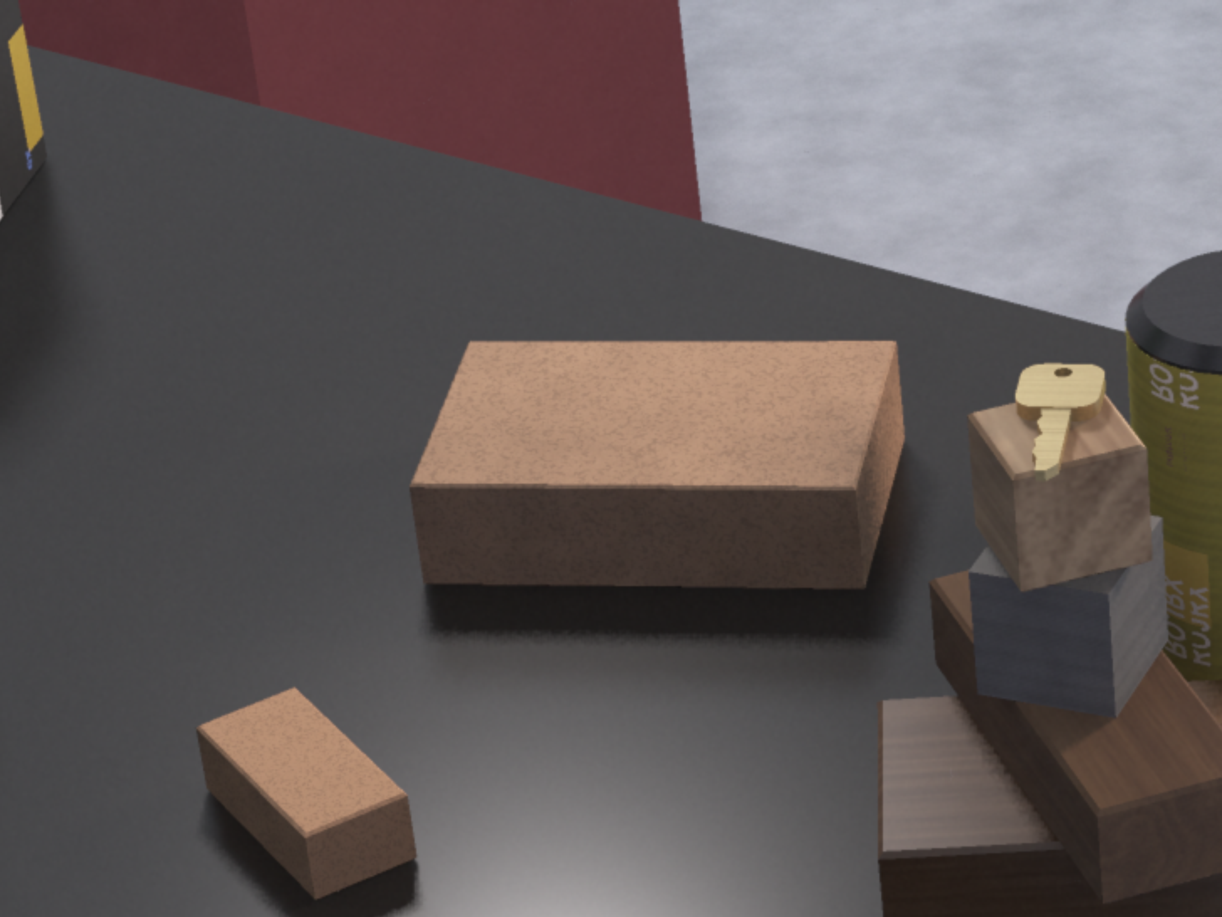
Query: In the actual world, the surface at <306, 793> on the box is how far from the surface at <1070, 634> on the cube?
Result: Around 217 mm, point to point.
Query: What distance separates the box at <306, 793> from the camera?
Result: Roughly 1215 mm.
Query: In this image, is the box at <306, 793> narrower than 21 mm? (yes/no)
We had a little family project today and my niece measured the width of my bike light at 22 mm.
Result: No
